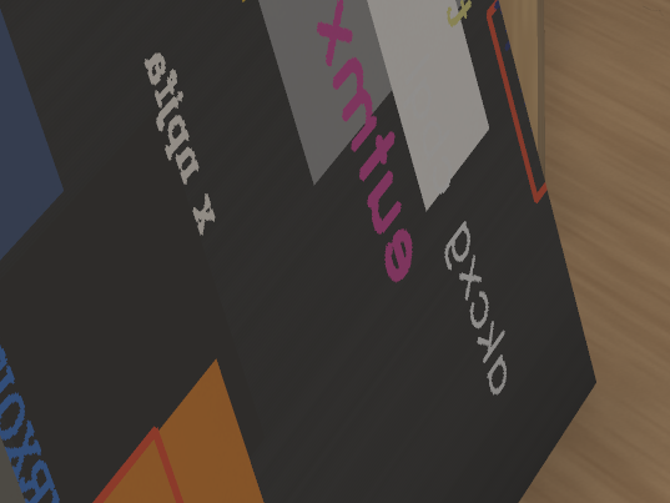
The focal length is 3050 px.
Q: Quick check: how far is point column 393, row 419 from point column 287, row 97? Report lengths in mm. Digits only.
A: 67
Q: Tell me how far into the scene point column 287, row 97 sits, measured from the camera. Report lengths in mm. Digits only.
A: 491
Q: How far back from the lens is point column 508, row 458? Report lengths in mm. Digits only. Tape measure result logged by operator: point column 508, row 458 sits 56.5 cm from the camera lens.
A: 565
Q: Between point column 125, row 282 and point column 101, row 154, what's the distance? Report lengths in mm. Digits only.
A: 20
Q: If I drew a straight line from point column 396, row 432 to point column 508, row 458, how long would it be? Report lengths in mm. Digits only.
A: 44
